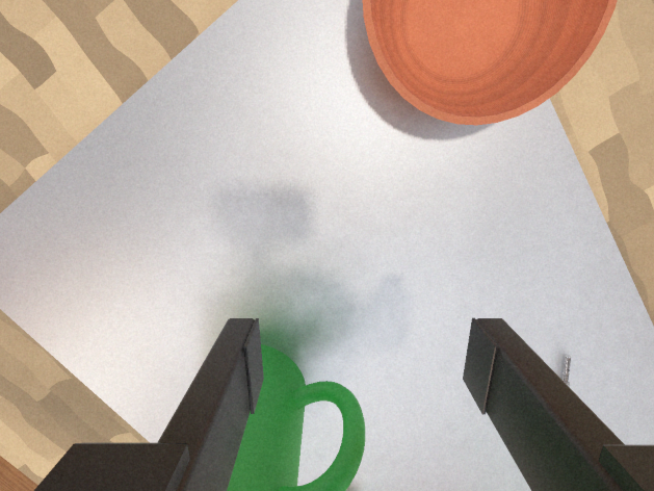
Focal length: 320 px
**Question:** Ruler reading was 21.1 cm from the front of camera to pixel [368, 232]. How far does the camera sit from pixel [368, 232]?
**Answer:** 21.1 cm.

